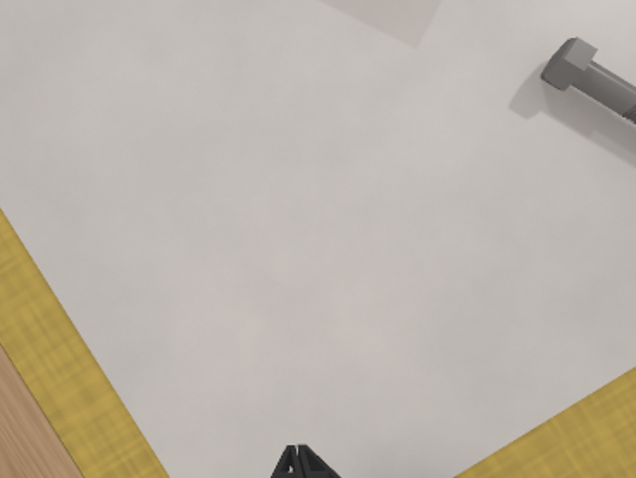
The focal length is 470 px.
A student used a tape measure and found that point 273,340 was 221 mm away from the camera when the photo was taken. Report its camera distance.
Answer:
221 mm
